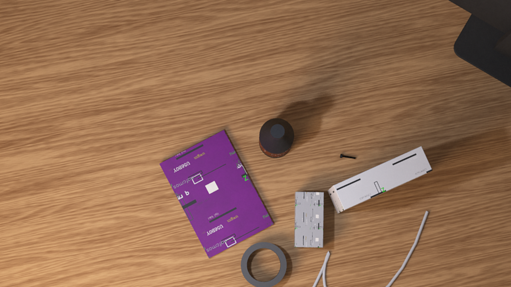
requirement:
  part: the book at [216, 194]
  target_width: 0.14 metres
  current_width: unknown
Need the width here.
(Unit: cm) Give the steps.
Depth ≈ 364.2 cm
Endpoints: (184, 211), (248, 177)
Span in the image = √((248 − 184)² + (211 − 177)²) = 72 px
Focal length ≈ 1600 px
True span = depth × span in the image / focal length = 364.2 × 72 / 1600 = 16.4 cm
